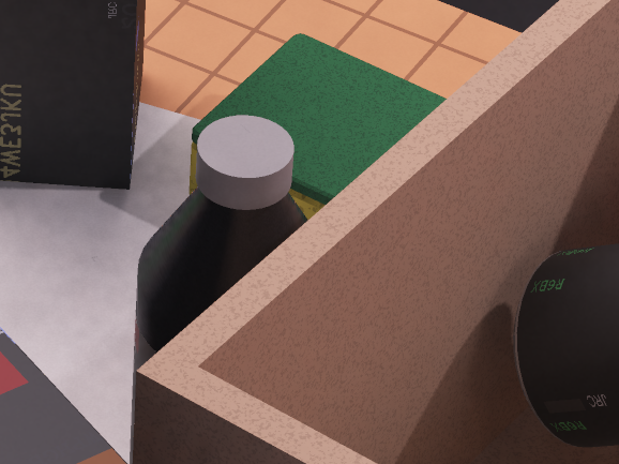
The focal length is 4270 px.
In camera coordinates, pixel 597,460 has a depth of 1.47 m.
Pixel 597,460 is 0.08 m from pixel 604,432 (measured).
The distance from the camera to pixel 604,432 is 1.47 m.
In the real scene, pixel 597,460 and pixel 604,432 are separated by 0.08 m, point to point.
